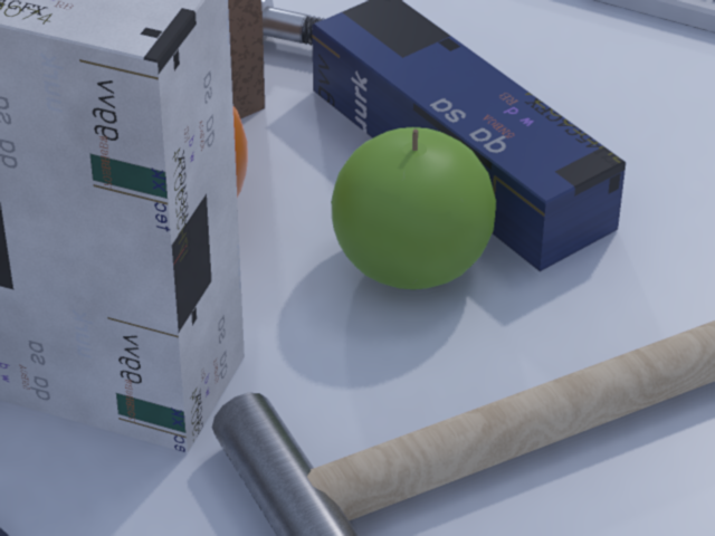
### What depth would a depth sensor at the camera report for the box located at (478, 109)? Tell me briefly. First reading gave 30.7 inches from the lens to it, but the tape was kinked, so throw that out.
Roughly 36.9 inches from the viewpoint.

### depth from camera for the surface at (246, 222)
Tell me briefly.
Roughly 37 inches from the viewpoint.

